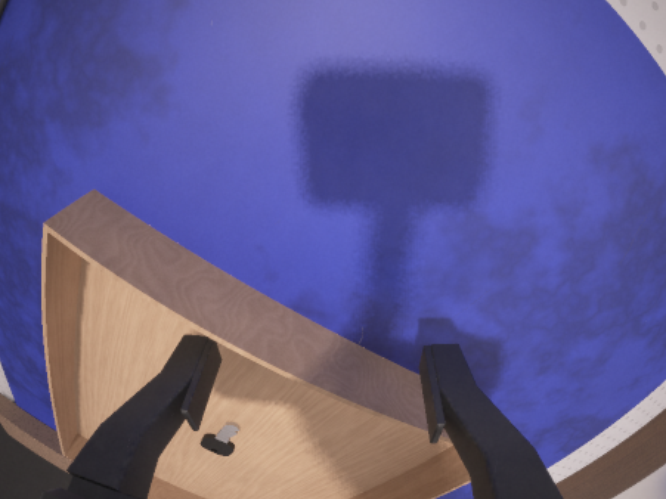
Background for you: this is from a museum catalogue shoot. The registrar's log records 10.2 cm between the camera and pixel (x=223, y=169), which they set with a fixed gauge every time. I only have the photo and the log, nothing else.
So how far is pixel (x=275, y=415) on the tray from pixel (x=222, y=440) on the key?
roughly 4.6 cm
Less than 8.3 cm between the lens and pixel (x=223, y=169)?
nope
